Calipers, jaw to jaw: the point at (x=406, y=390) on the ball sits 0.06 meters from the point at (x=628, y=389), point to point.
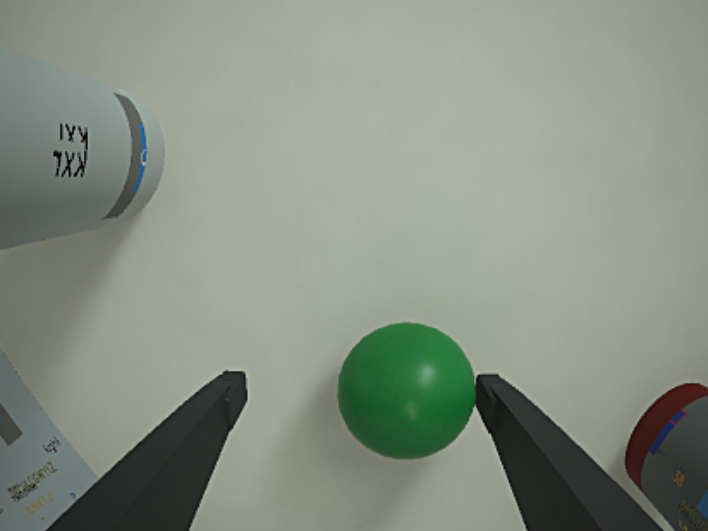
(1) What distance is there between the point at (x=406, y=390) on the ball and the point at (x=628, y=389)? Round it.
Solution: 0.06 meters.
